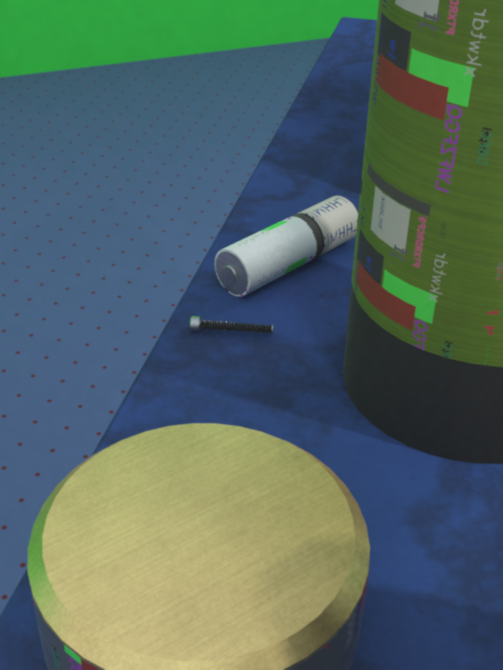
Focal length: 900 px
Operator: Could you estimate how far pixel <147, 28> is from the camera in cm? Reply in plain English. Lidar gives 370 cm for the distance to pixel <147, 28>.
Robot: The camera is 370cm from pixel <147, 28>.
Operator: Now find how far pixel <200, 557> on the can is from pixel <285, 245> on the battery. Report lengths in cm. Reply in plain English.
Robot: Straight line: 24.1cm.
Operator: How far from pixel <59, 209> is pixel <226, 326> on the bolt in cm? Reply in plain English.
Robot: It comes to 231.4cm.
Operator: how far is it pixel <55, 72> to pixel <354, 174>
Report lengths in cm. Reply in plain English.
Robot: 327.2cm
